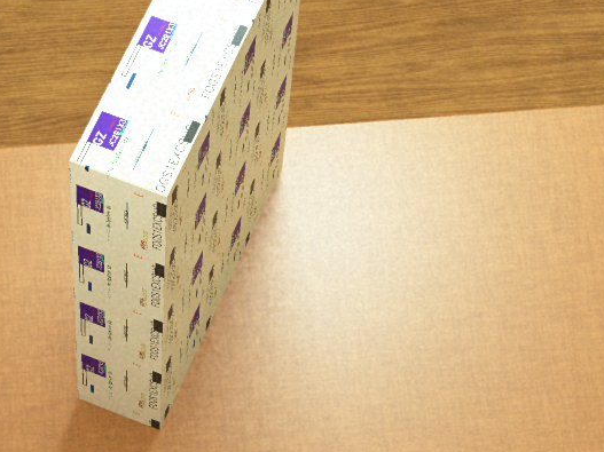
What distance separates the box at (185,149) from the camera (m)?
1.33
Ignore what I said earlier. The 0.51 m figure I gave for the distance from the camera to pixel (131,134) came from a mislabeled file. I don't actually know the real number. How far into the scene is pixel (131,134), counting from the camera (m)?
1.33
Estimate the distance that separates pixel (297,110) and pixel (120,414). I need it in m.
1.19
